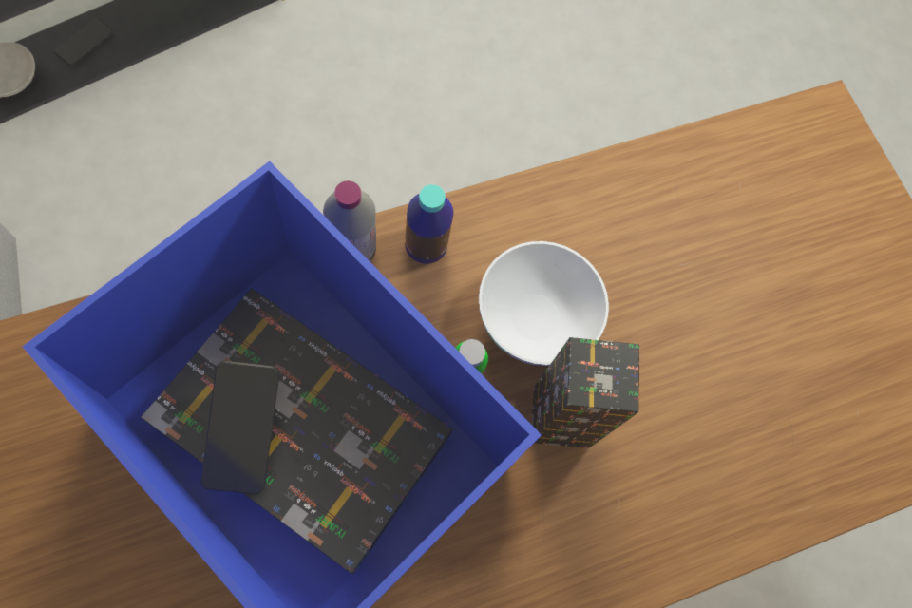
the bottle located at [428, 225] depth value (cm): 97.6
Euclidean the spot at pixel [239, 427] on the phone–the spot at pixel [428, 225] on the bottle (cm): 31.8
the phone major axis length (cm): 14.1
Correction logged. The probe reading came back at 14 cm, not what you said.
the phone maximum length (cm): 14
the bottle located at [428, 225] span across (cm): 5.4
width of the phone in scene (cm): 6.8
